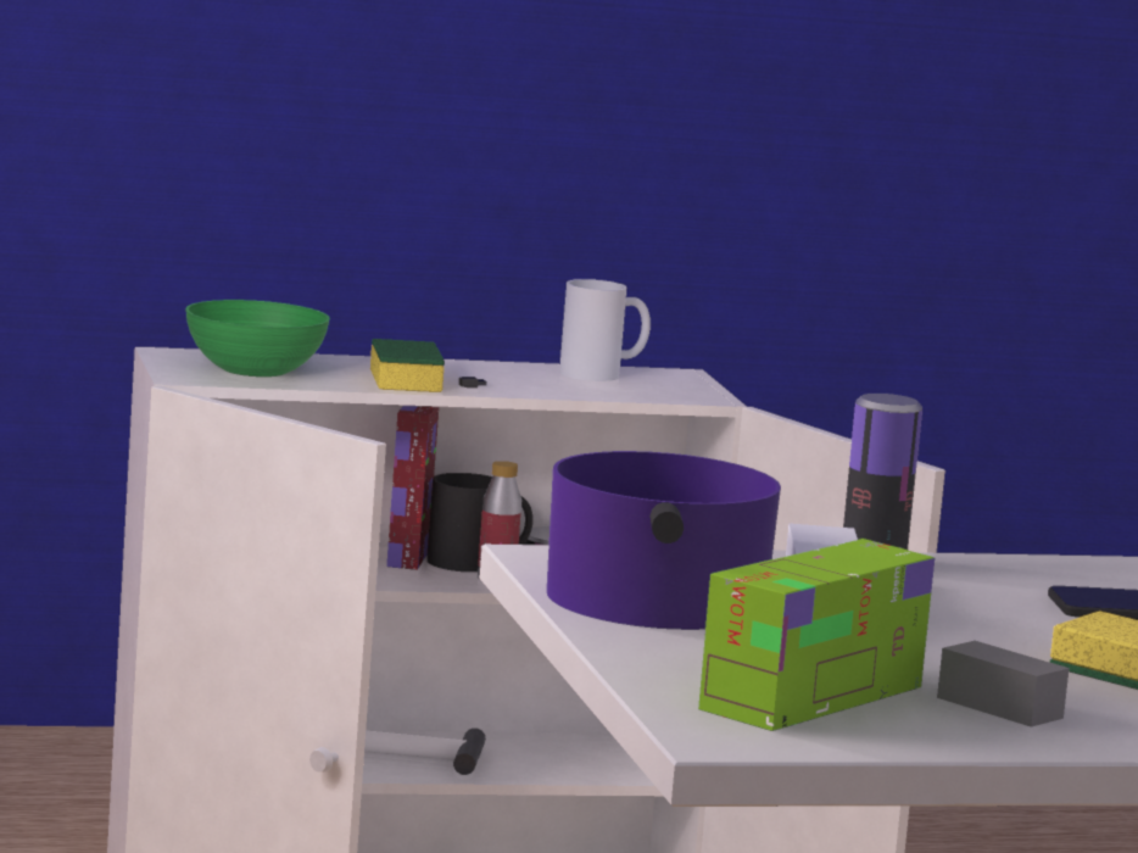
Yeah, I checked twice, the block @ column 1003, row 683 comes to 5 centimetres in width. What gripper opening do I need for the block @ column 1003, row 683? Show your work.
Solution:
Real span = 5.0 cm (your figure)
No estimate is needed, so the answer is 5.0 cm.
